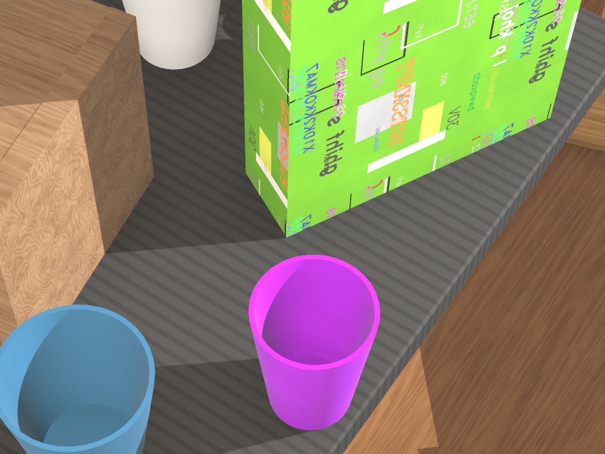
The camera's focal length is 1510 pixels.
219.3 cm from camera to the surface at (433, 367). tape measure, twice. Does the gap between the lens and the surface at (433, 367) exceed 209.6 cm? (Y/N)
Y

